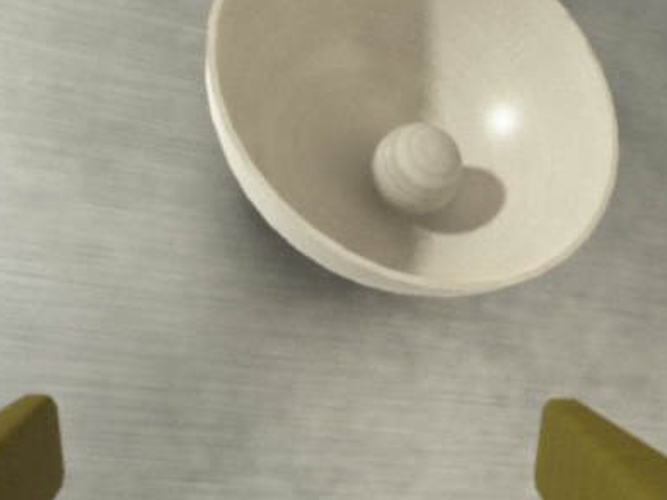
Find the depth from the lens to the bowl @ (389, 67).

Around 31.9 cm.

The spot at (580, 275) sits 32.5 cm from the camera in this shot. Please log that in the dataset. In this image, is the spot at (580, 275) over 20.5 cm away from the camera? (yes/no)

Yes

